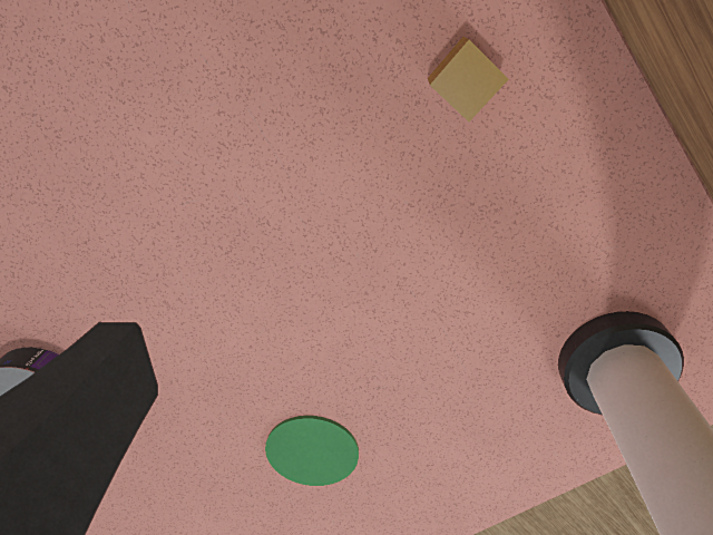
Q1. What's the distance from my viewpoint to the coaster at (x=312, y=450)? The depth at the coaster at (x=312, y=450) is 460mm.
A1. 460mm

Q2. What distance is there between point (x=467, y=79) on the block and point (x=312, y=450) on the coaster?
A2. 342mm

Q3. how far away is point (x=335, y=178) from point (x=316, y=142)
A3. 27mm

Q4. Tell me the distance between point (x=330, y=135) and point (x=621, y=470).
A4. 1803mm

